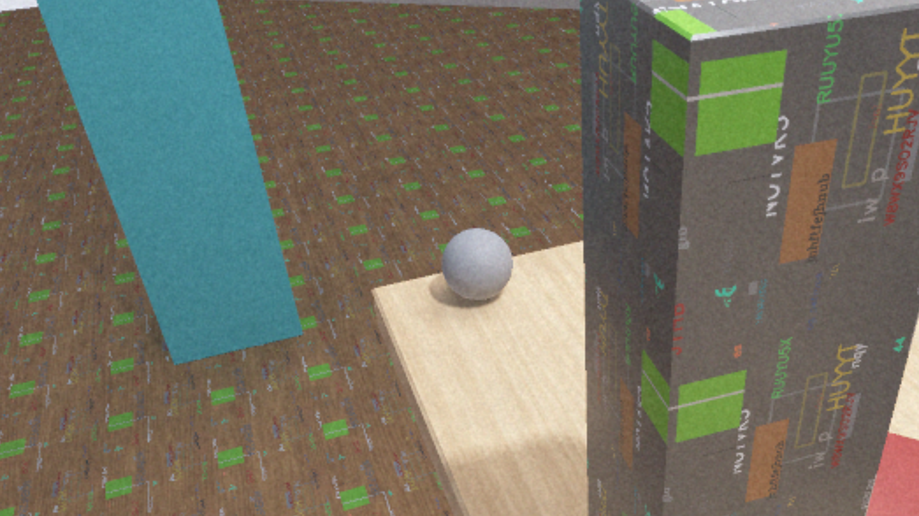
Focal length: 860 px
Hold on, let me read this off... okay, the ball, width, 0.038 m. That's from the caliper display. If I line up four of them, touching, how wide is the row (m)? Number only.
0.152

